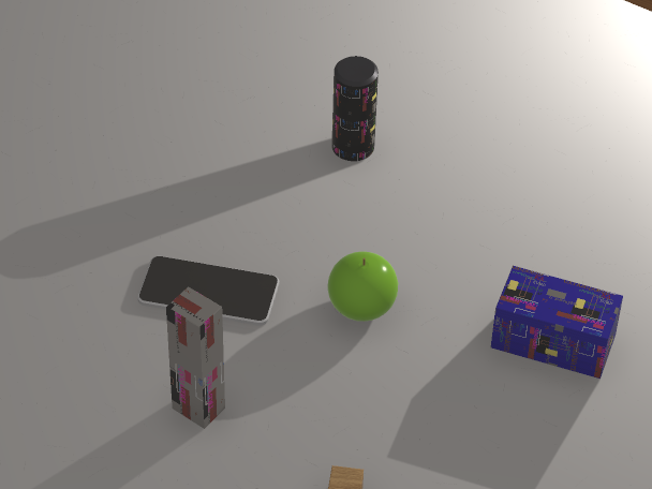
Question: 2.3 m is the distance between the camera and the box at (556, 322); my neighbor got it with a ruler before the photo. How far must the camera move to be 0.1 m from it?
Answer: 2.2 m

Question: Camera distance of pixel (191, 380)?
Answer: 2.2 m

